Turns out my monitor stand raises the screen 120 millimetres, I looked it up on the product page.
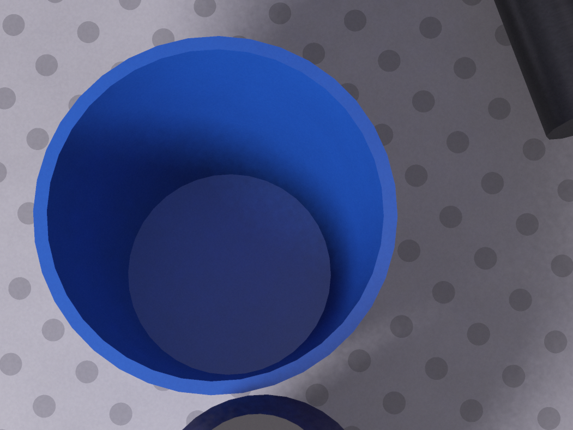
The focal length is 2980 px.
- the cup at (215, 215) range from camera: 732 millimetres
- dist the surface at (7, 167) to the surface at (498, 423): 137 millimetres
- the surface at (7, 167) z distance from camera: 739 millimetres
